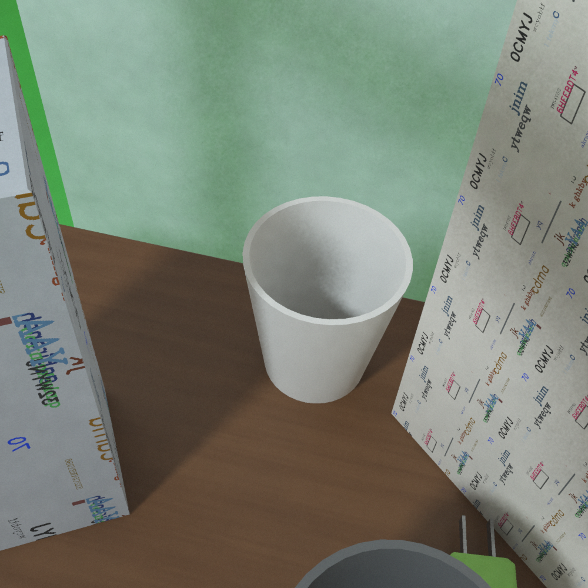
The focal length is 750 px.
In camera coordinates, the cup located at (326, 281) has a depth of 397 millimeters.
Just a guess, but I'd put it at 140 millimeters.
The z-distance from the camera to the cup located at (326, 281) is 397 millimeters.
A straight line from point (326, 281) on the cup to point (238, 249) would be 575 millimeters long.
